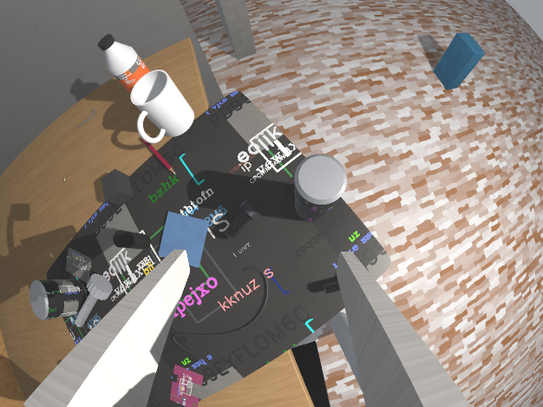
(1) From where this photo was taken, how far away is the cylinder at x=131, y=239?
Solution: 322 millimetres
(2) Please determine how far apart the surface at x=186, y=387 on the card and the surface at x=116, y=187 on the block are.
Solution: 365 millimetres
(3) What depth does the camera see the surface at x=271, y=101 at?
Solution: 1224 millimetres
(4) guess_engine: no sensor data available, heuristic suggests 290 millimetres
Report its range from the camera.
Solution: 1224 millimetres
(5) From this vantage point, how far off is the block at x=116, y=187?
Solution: 357 millimetres
